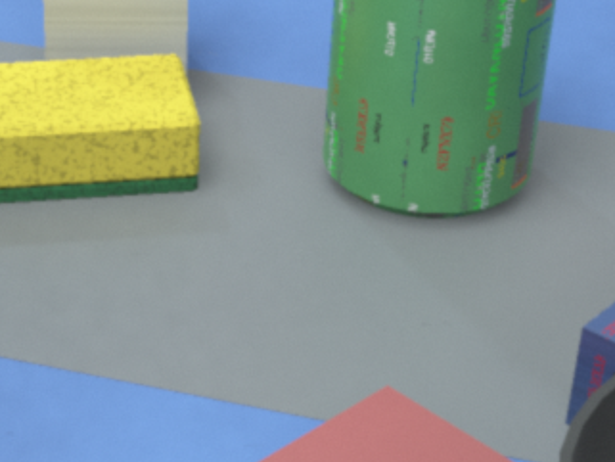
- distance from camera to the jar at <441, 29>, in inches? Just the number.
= 23.9
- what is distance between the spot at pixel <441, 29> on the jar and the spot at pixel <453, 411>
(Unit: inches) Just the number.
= 5.2
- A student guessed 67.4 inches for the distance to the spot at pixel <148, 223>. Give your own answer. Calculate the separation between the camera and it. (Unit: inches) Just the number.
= 25.2
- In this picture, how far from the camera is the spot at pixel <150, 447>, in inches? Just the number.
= 21
